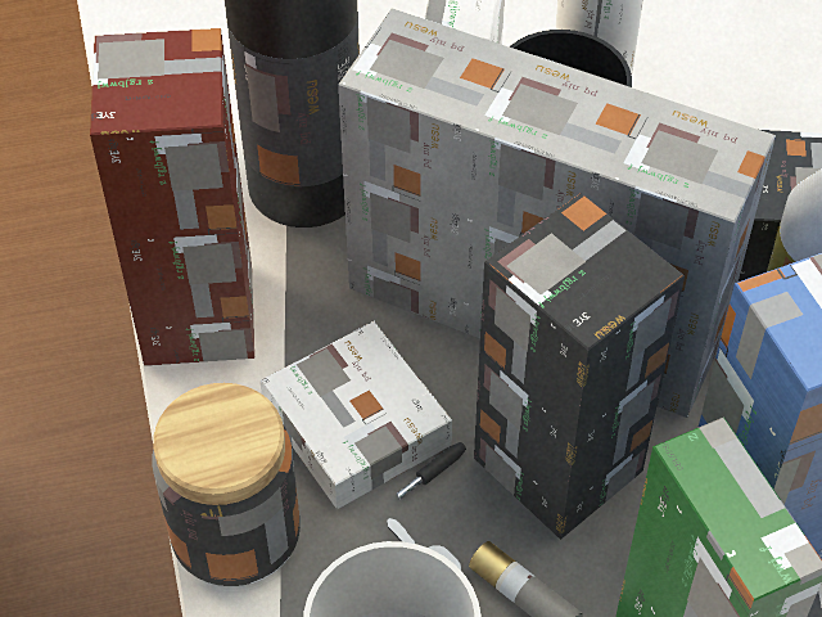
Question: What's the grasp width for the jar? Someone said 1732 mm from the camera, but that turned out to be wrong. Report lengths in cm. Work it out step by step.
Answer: Depth ≈ 84.7 cm
Edge pixels: (160, 501), (293, 467)
Size in the image = √((293 - 160)² + (501 - 467)²) = 137 px
Focal length ≈ 1650 px
True size = depth · size in the image / focal length = 84.7 · 137 / 1650 = 7.0 cm
